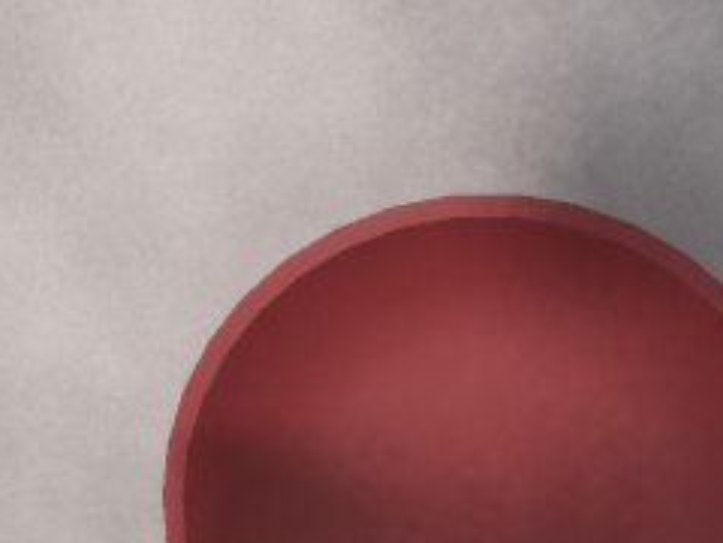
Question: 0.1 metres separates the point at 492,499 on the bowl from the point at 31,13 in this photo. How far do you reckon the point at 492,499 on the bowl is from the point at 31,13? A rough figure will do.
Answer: 0.1 metres.

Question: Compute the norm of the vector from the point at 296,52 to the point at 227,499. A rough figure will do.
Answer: 0.07 metres.

